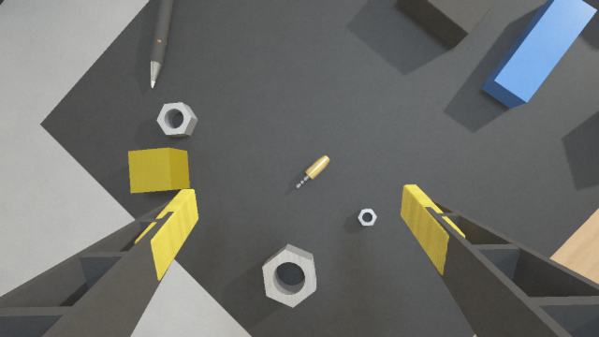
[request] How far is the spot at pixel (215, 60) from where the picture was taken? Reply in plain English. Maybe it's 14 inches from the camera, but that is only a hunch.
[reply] Seen from the camera, the spot at pixel (215, 60) lies at a depth of 10 inches.
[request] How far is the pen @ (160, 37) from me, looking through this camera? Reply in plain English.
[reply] The depth of the pen @ (160, 37) is 10 inches.
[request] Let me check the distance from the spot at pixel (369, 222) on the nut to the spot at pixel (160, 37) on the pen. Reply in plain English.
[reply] Measured in 3D, the distance from the spot at pixel (369, 222) on the nut to the spot at pixel (160, 37) on the pen is 9 inches.
